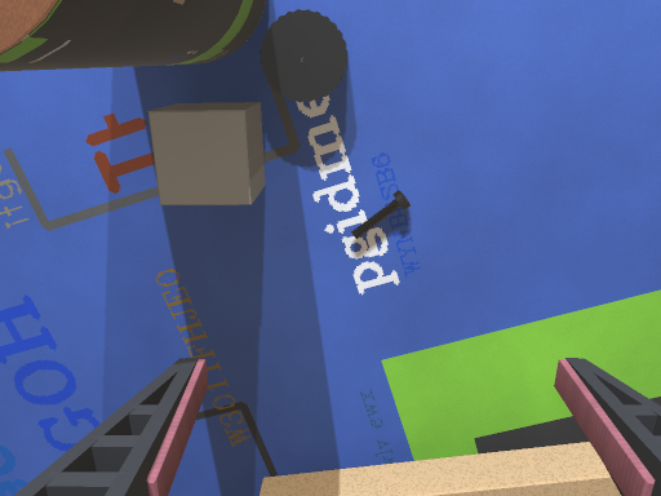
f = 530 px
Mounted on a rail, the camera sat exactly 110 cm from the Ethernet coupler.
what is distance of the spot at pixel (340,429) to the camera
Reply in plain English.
Seen from the camera, the spot at pixel (340,429) lies at a depth of 24 cm.
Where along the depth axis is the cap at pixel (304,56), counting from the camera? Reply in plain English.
The distance from the camera to the cap at pixel (304,56) is 17 cm.
